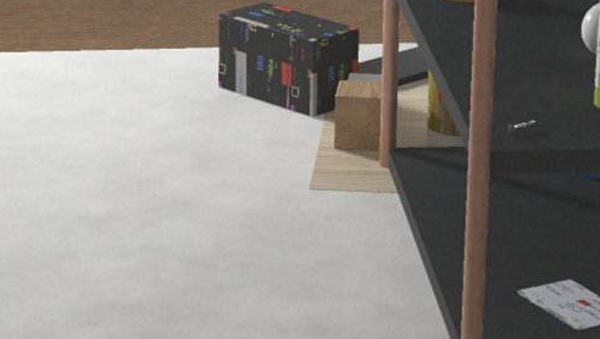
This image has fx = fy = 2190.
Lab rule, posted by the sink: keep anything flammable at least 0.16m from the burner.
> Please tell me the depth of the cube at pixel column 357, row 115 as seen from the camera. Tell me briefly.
That's 2.14m.
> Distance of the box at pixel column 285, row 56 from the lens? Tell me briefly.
Depth: 2.26m.
